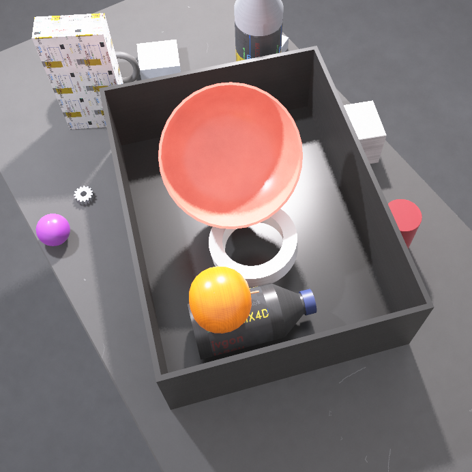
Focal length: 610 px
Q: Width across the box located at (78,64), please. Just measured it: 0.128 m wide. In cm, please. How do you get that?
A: Real size = 12.8 cm (from the question)
There's nothing to calculate: the width is 12.8 cm.
